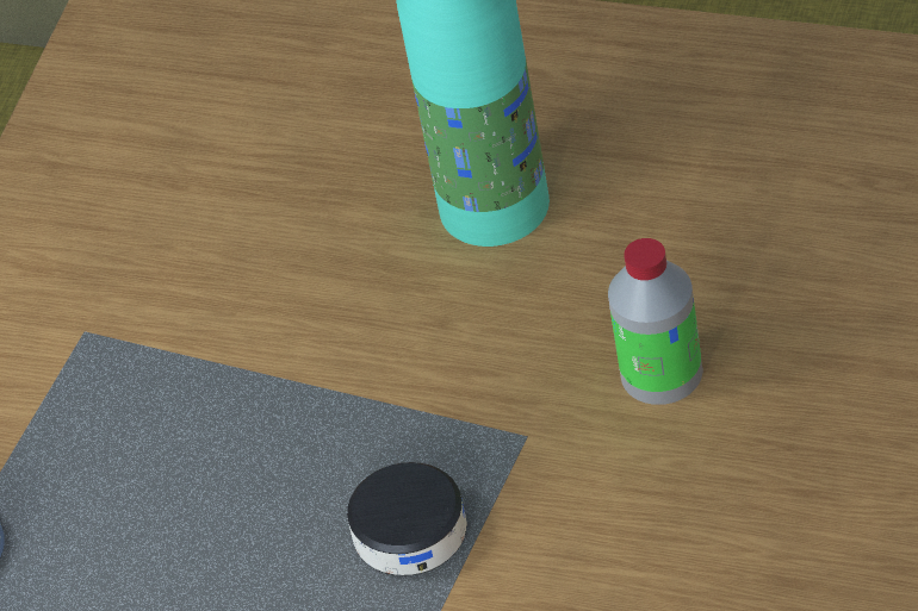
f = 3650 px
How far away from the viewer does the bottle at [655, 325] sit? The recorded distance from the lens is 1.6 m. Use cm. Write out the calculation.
Distance from the camera = 160.0 cm (as stated)
There's nothing to calculate: the depth is 160.0 cm.
